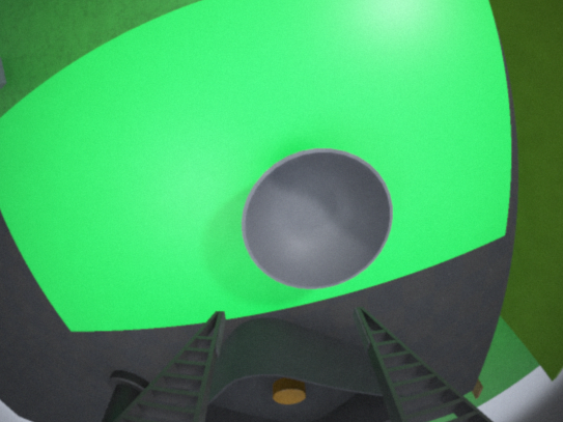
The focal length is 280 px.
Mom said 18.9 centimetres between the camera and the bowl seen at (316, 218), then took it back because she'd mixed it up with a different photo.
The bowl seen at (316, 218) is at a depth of 27.3 centimetres.
